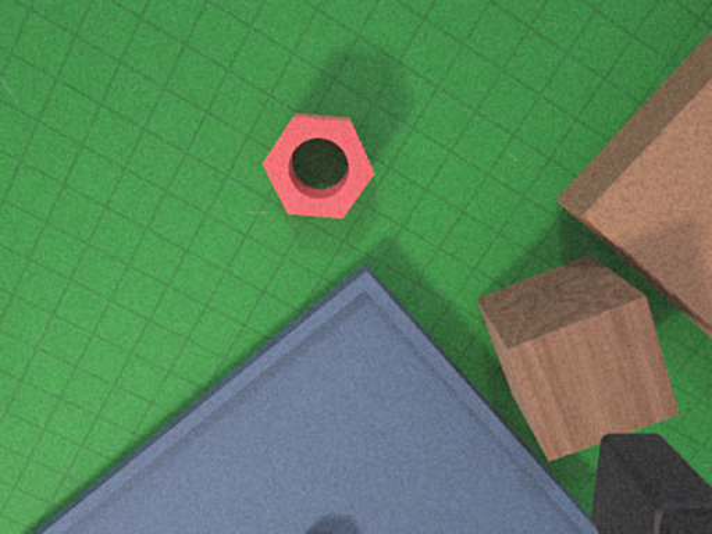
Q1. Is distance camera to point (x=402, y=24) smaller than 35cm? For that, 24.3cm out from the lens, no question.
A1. Yes.

